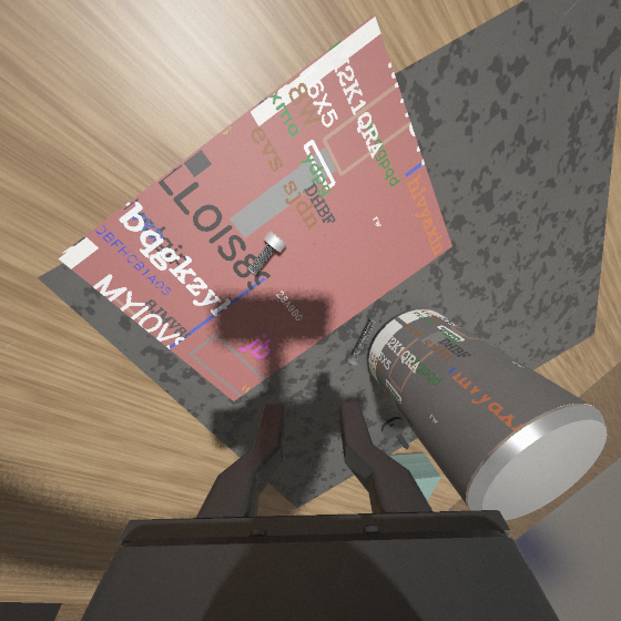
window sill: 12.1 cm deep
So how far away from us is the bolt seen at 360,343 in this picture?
Maybe 19.4 cm.

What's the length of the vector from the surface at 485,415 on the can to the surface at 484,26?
19.9 cm

